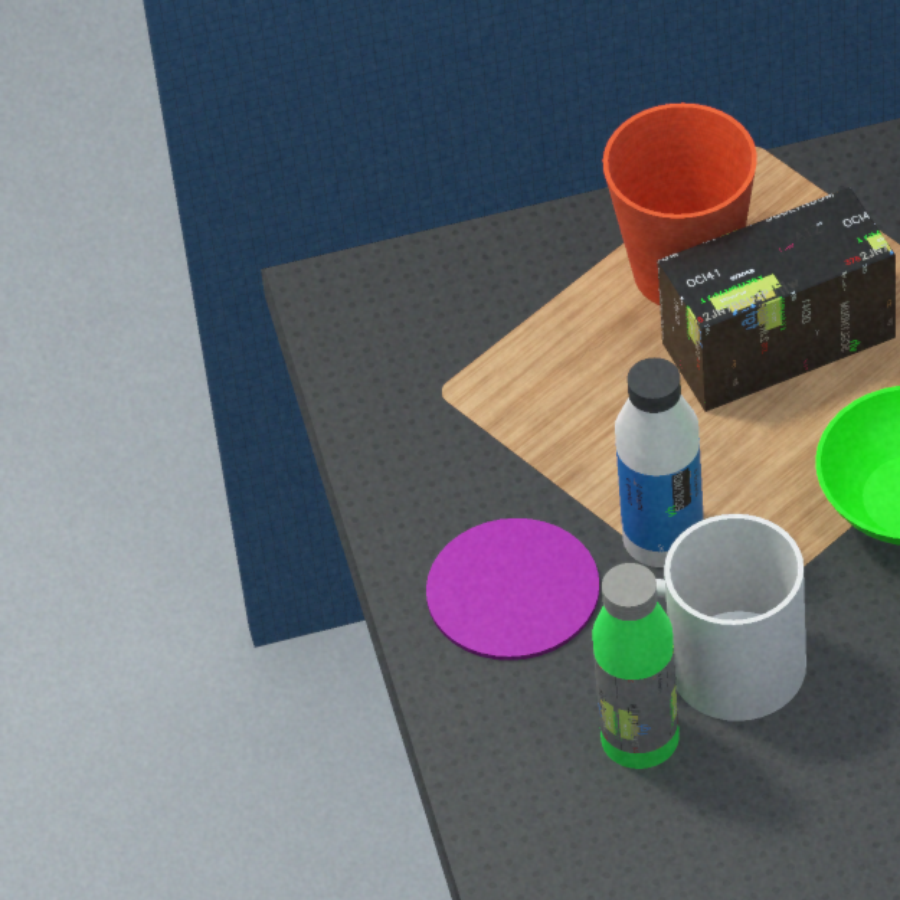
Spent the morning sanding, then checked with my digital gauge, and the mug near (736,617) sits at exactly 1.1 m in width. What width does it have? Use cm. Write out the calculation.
1.1 m can't be right, so I'll go by the picture.
Distance ≈ 288.8 cm
Edges: (670, 619), (804, 615)
Size in the image = √((804 − 670)² + (619 − 615)²) = 134 px
Focal length ≈ 5160 px
Physical size = distance × size in the image / focal length = 288.8 × 134 / 5160 = 7.5 cm
